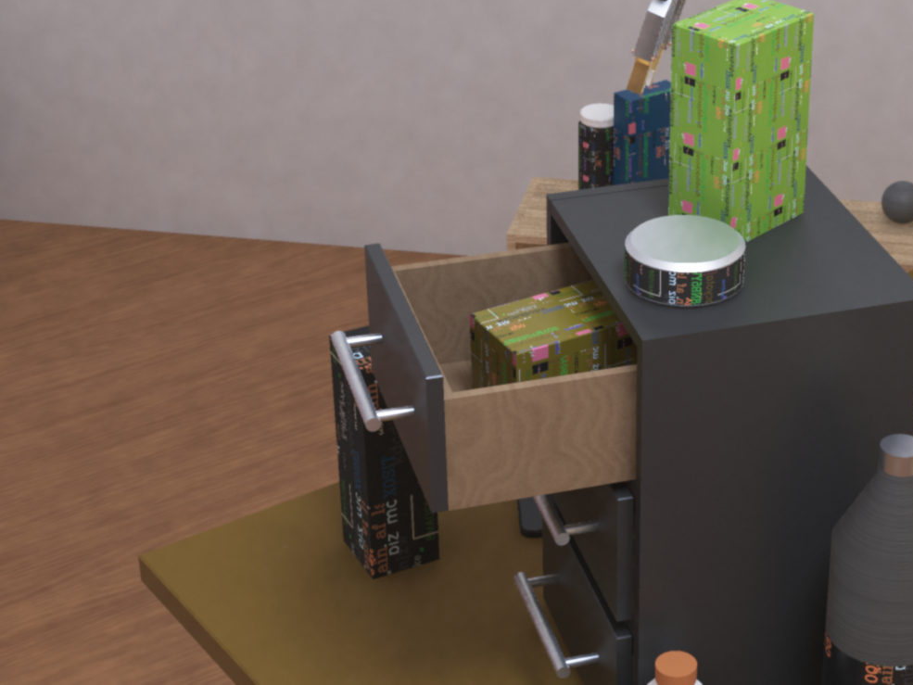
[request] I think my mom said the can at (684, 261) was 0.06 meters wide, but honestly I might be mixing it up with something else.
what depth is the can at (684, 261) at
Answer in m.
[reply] 1.44 meters
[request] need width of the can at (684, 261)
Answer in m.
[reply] 0.08 meters
